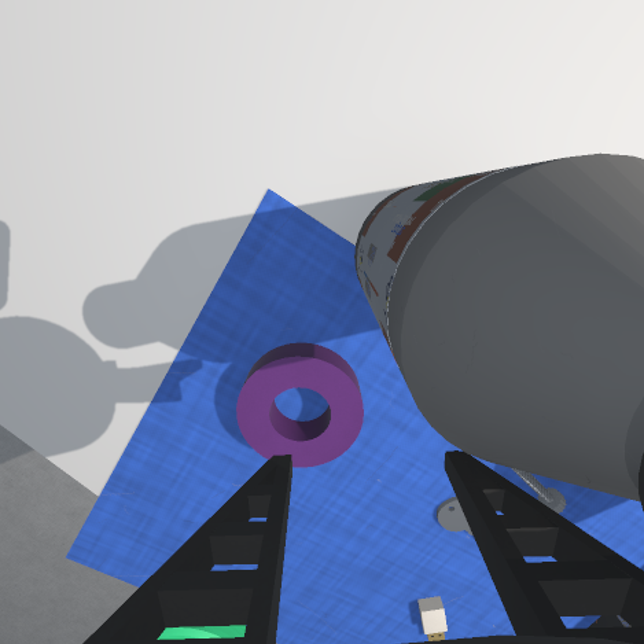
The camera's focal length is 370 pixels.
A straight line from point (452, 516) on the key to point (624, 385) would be 22.7 centimeters long.
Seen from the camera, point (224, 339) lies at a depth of 19.9 centimeters.
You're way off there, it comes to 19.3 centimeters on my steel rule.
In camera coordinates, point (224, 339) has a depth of 19.3 centimeters.
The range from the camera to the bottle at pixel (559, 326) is 4.8 centimeters.
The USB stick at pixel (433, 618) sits 24.4 centimeters from the camera.
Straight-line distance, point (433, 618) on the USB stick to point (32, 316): 30.5 centimeters.
